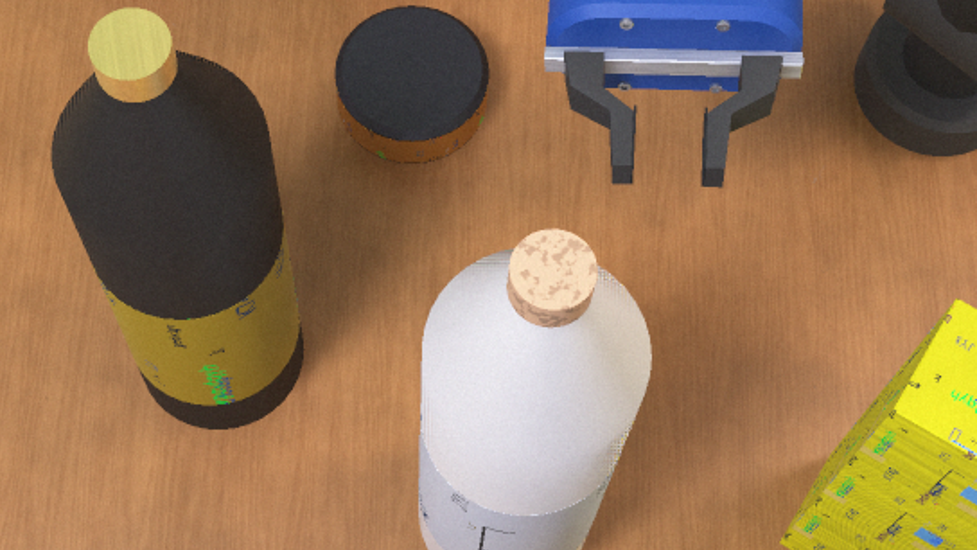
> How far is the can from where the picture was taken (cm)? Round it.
90 cm
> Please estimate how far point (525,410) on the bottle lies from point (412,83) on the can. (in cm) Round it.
34 cm
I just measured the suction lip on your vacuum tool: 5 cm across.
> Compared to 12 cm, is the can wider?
No
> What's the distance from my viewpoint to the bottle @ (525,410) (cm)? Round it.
60 cm
